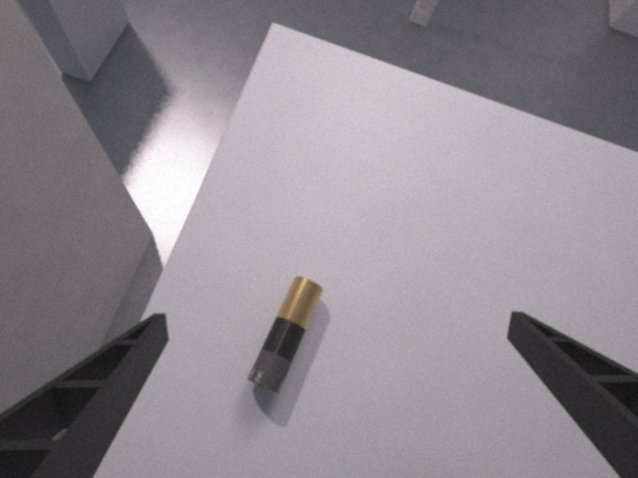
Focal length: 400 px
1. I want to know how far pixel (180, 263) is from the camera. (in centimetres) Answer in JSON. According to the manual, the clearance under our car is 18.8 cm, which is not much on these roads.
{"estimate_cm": 26.6}
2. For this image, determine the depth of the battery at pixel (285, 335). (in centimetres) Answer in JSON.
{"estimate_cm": 24.2}
